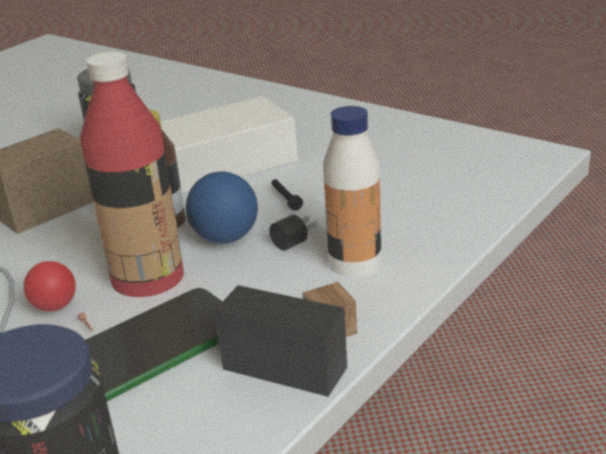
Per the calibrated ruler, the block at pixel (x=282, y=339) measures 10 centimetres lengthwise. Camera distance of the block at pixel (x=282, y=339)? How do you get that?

Physical size ~ 10.0 cm (from the question)
Edge pixels: (217, 326), (346, 354)
Apparent size = sqrt((346 - 217)**2 + (354 - 326)**2) = 132 px
Focal length ~ 890 px
Distance from the camera = focal length * physical size / apparent size = 890 * 10.0 / 132 = 67.4 cm
